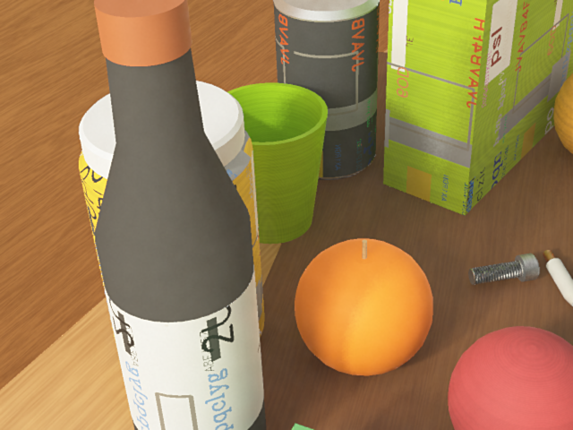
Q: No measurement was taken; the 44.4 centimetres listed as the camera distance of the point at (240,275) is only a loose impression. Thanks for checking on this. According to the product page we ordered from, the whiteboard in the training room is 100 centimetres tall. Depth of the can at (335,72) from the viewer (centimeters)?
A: 55.8 centimetres.
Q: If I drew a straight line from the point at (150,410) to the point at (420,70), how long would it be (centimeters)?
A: 27 centimetres.
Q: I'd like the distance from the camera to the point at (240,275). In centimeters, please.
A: 34.5 centimetres.
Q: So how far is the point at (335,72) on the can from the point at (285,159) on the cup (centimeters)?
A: 7.9 centimetres.
